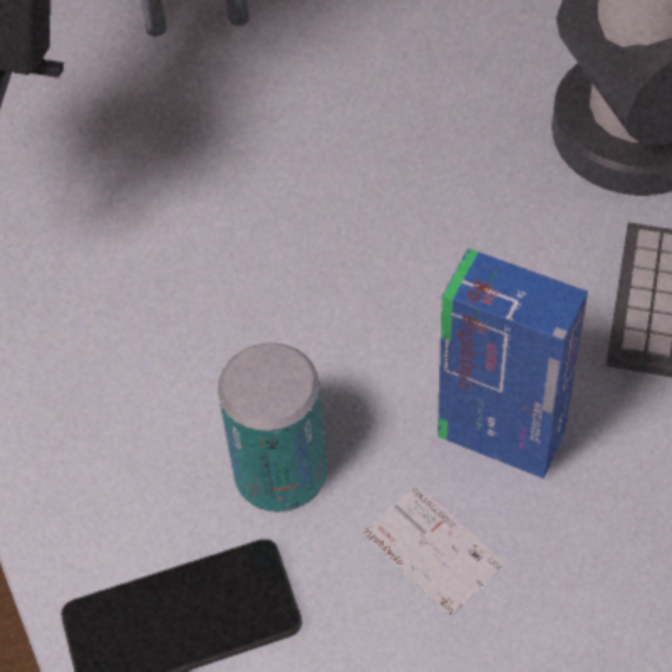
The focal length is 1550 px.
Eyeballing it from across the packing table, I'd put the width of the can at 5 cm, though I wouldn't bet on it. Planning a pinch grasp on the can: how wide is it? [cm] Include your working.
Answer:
Distance from the camera ≈ 100.9 cm
Endpoints: (225, 432), (322, 423)
Size in pixels = √((322 − 225)² + (432 − 423)²) = 97 px
Physical size = distance from the camera × size in pixels ÷ focal length = 100.9 × 97 ÷ 1550 = 6.3 cm
